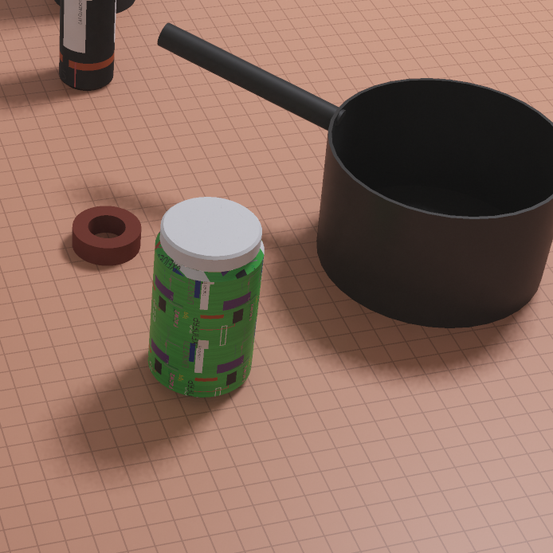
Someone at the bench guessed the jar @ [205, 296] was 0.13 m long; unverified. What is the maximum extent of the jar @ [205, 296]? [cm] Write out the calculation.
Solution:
Distance: about 126.9 cm
Endpoints: (193, 396), (215, 198)
Size in pixels = sqrt((215 - 193)^2 + (396 - 198)^2) = 199 px
Focal length: about 1680 px
Physical size = distance * size in pixels / focal length = 126.9 * 199 / 1680 = 15.0 cm
